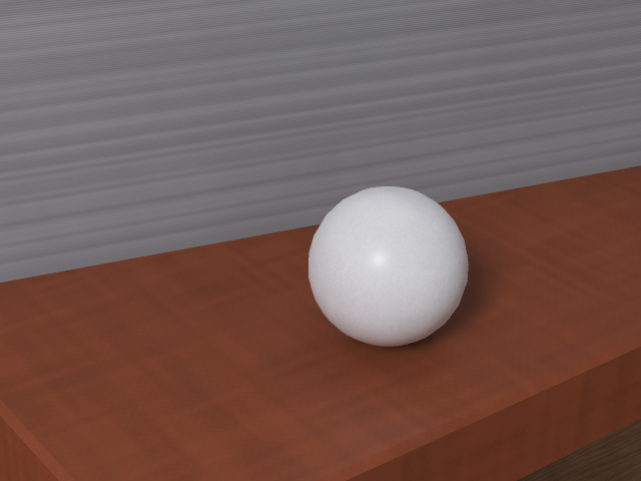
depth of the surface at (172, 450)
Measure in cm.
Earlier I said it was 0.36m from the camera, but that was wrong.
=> 30.9
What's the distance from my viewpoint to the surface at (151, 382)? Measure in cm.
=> 33.5
